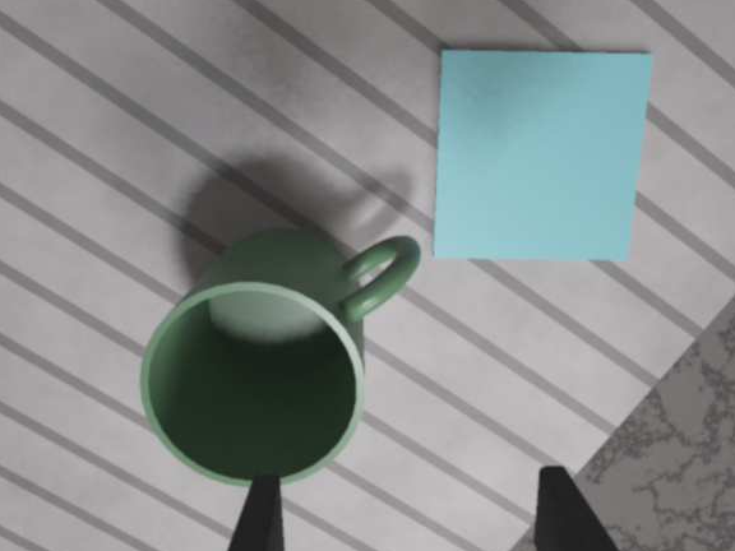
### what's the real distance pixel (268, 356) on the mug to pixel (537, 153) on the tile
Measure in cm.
17 centimetres

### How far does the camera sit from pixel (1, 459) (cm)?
34.6 centimetres

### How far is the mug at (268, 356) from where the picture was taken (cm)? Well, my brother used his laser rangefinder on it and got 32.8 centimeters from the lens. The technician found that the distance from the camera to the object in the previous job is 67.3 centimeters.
32.8 centimetres

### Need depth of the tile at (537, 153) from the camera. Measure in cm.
30.3 centimetres

